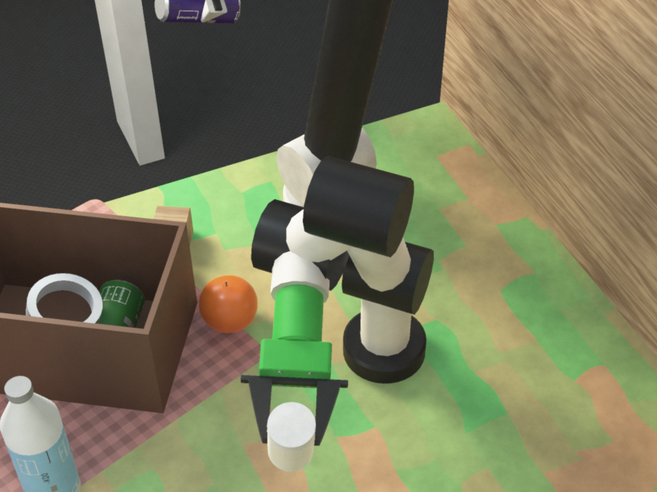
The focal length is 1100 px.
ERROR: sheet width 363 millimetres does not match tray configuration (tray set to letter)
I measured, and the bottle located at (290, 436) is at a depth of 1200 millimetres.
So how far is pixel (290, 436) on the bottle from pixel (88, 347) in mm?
About 390 millimetres
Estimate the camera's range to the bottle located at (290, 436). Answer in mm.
1200 millimetres
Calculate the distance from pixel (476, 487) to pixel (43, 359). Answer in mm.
About 608 millimetres
